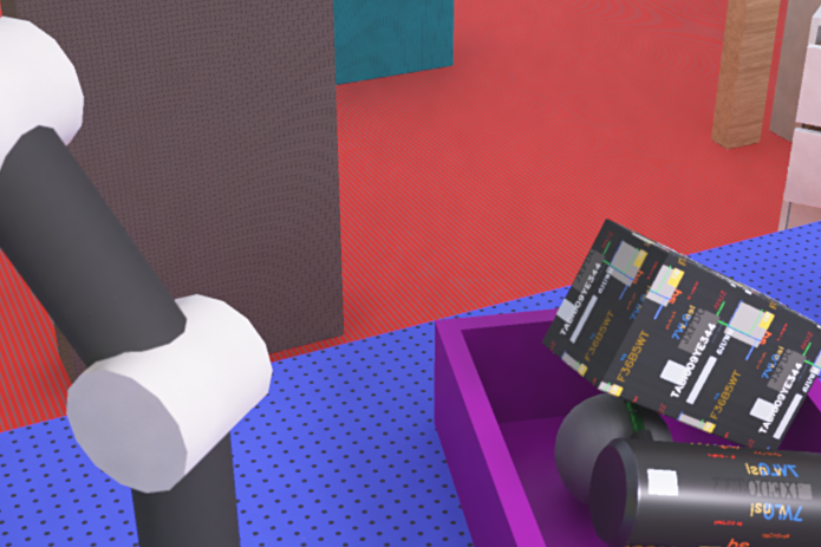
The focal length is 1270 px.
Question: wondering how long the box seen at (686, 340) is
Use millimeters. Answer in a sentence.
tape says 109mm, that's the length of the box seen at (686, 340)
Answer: No need to estimate: it's 109mm.

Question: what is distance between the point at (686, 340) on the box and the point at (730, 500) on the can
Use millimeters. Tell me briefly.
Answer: 68mm

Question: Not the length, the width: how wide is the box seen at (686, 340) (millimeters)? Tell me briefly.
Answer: 59mm wide.

